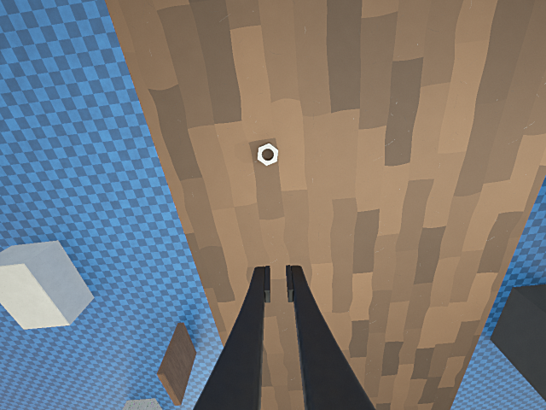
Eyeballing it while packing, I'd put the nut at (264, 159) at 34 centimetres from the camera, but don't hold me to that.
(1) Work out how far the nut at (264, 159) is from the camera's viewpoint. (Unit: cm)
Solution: 38.4 centimetres
